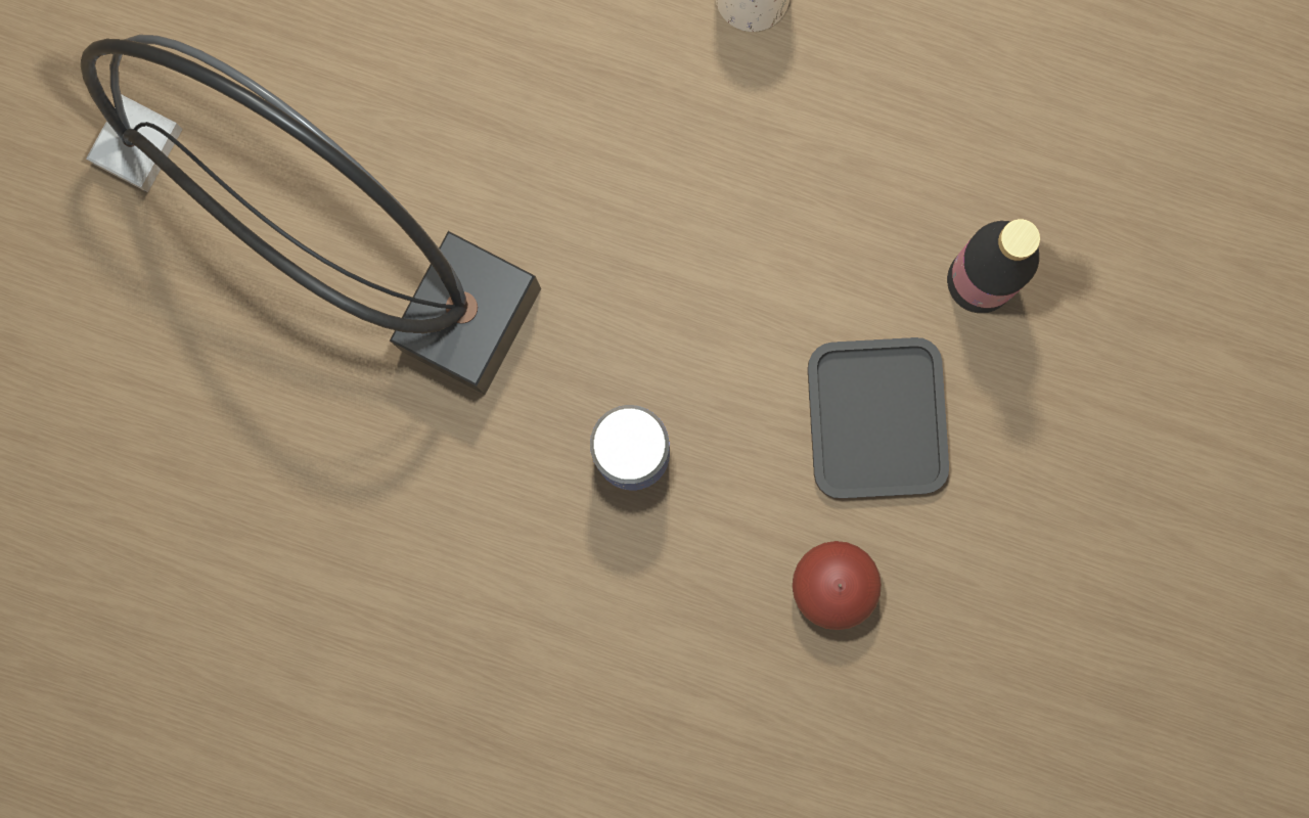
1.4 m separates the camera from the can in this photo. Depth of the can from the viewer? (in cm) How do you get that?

Depth = 140.0 cm (given)
There's nothing to calculate: the depth is 140.0 cm.
